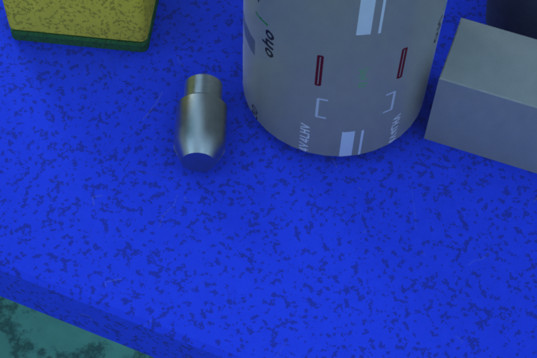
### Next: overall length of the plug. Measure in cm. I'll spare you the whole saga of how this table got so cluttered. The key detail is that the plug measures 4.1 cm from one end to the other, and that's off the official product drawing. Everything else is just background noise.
4.1 centimeters

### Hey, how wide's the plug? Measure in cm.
About 2 centimeters

